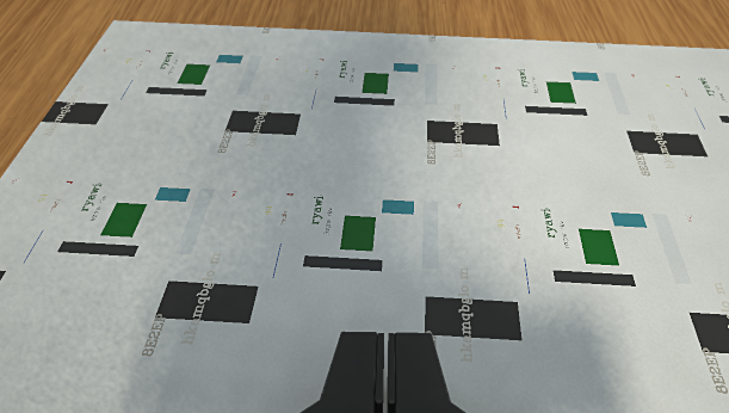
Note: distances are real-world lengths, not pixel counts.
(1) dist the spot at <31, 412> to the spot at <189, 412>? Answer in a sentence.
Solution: The distance from the spot at <31, 412> to the spot at <189, 412> is 3.9 cm.
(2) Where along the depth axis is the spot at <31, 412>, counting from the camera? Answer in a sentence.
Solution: The camera is separated from the spot at <31, 412> by 12.3 cm.
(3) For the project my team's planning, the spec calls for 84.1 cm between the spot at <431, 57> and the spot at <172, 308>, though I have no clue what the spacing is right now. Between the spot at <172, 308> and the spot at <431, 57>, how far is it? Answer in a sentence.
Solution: The 3D distance between the spot at <431, 57> and the spot at <172, 308> comes to 14.4 cm.
